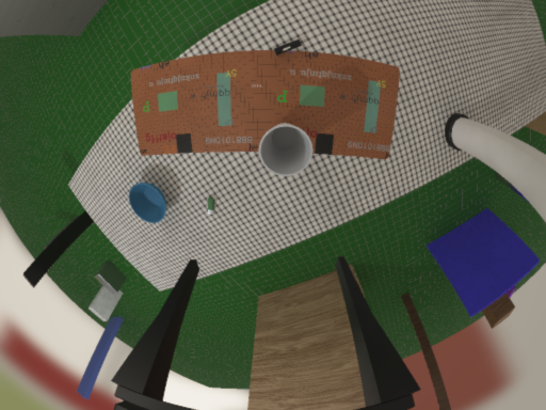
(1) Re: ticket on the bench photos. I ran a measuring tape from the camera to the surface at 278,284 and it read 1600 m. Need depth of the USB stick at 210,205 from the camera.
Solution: 480 mm
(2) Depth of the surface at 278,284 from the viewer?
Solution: It looks closer to 1605 mm, so I'd double-check that 1600 m.
